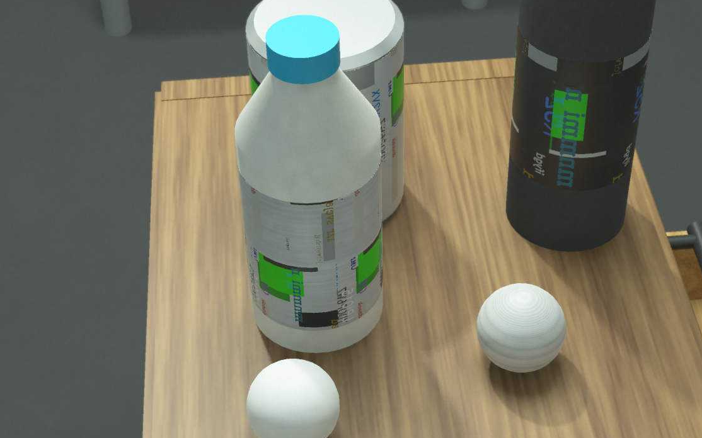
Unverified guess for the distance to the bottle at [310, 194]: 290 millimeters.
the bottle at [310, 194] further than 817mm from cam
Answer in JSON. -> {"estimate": false}
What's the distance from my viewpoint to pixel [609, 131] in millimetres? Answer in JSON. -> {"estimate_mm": 653}
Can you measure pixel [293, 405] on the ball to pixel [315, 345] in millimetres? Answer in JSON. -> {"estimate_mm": 68}
